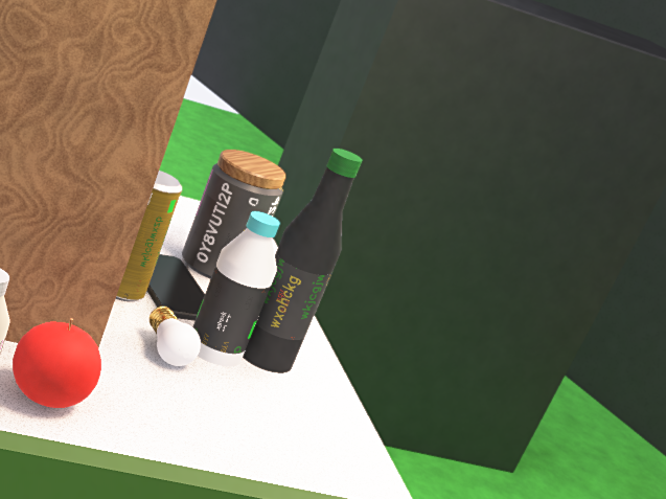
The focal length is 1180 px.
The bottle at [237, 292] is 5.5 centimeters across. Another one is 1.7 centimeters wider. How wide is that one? 7.2 centimeters
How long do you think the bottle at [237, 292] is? Roughly 15.7 centimeters
